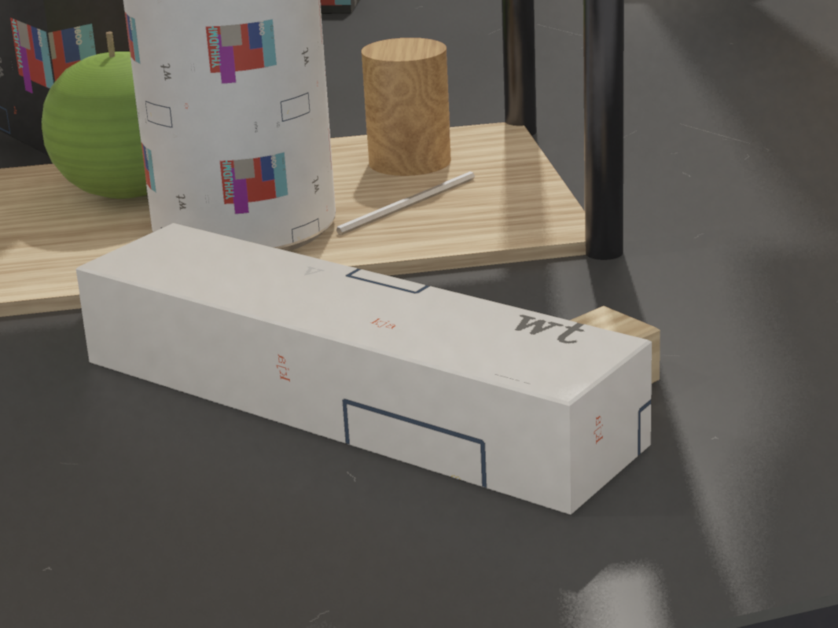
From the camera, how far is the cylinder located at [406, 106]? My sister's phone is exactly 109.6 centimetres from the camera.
about 71 centimetres
